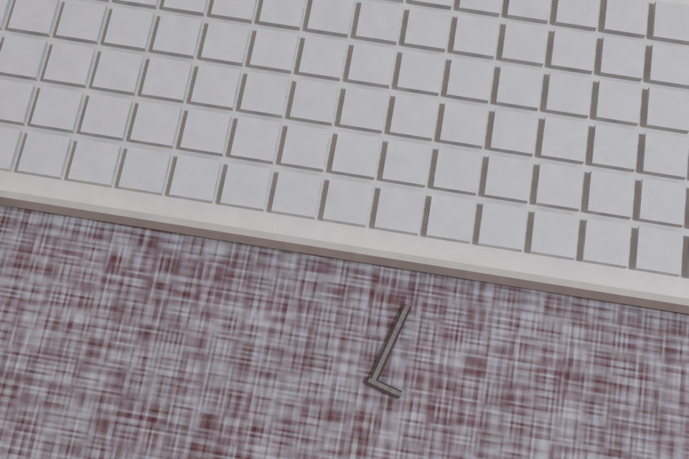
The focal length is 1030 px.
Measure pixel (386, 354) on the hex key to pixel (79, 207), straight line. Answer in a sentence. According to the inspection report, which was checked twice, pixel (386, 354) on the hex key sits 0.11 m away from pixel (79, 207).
The stated value is 0.11 m.
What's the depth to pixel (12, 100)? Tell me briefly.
Depth: 0.343 m.
